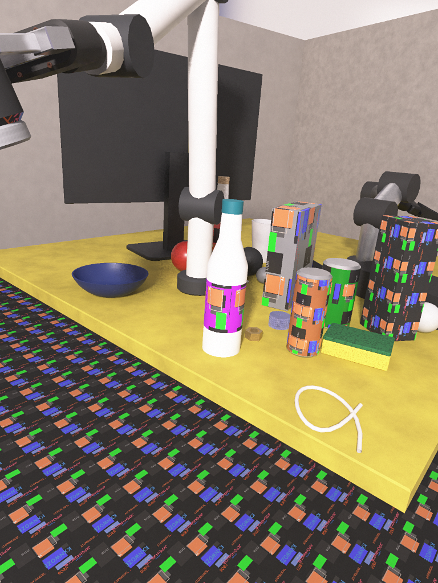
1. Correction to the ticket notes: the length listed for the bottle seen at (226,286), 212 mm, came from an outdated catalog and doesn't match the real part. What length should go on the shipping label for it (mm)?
233
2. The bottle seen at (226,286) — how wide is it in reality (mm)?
59
